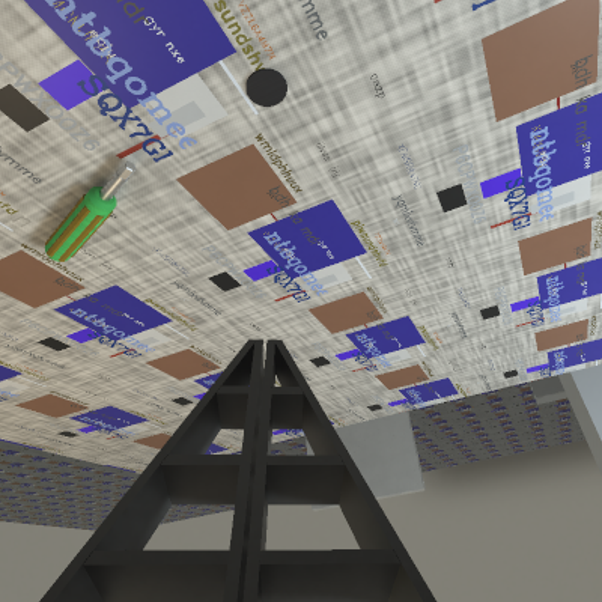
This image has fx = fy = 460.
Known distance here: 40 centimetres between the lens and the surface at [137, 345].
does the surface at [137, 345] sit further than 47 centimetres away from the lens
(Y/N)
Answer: N
